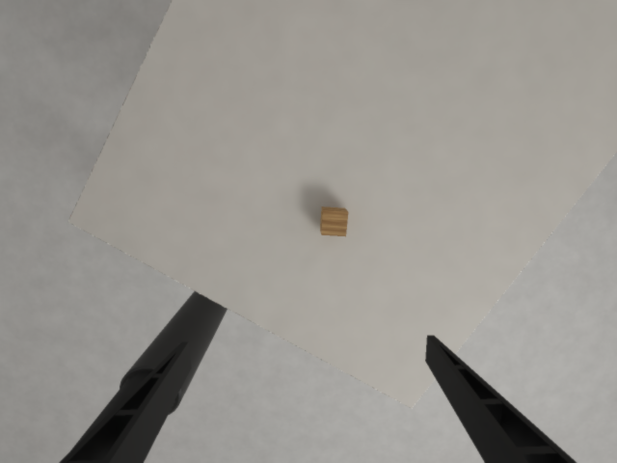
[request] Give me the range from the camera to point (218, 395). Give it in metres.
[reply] Roughly 1.375 metres.
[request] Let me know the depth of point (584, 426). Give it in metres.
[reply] Roughly 1.444 metres.
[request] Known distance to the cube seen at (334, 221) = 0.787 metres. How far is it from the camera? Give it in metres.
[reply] 0.787 metres.
